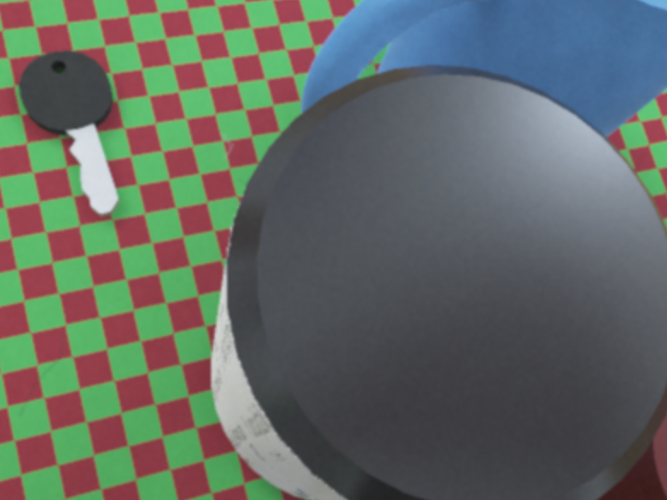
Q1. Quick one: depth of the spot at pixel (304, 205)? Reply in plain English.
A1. Depth: 10.4cm.

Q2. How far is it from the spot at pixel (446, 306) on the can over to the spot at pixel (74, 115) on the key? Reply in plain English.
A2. Roughly 15cm in a straight line.

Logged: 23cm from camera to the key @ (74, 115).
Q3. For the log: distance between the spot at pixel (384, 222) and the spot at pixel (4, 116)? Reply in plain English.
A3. Straight line: 16.4cm.

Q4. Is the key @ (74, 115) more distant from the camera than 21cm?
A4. yes

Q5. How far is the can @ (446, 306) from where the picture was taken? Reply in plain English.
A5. That's 11.1cm.

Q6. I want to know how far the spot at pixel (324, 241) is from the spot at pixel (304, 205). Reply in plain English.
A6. It comes to 0.6cm.

